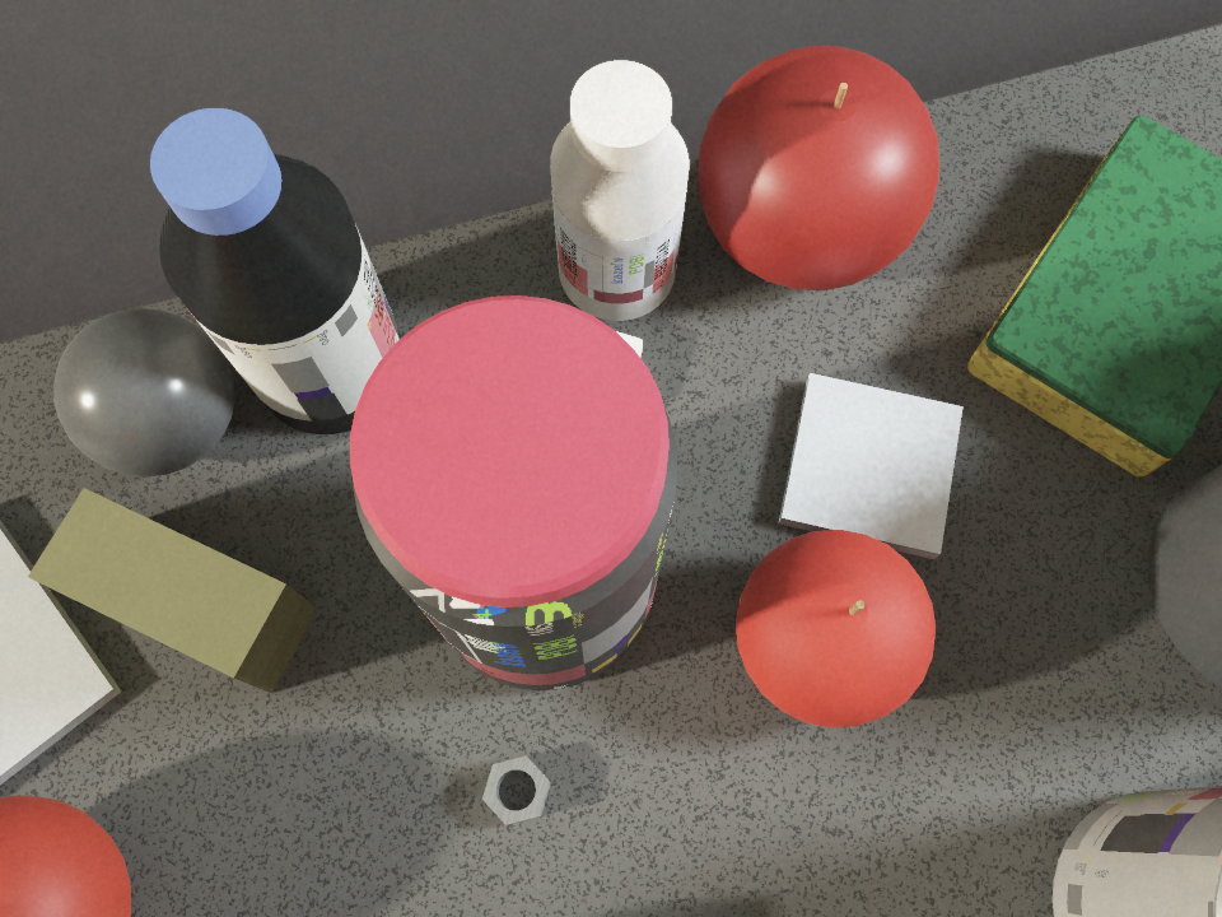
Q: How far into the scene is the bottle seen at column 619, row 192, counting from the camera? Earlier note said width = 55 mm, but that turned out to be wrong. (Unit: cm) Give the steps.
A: True span ≈ 4.2 cm
Endpoints: (551, 190), (685, 190)
Apparent span = 685 − 551 = 134 px
Focal length ≈ 1140 px
Depth = focal length × true span ÷ apparent span = 1140 × 4.2 ÷ 134 = 35.7 cm
